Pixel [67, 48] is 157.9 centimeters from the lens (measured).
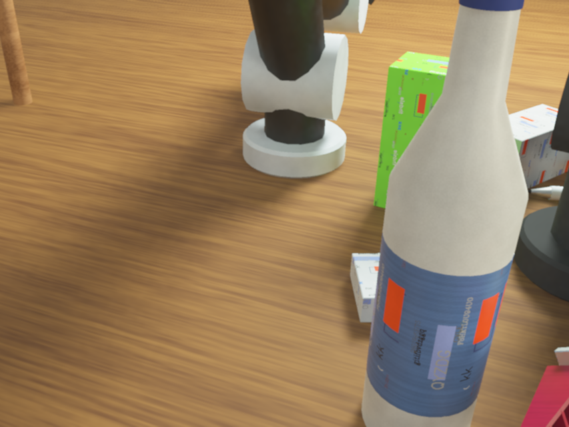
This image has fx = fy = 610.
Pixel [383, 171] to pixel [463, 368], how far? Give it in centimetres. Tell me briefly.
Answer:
It comes to 43 centimeters.
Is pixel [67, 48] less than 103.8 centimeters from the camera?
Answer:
Nope
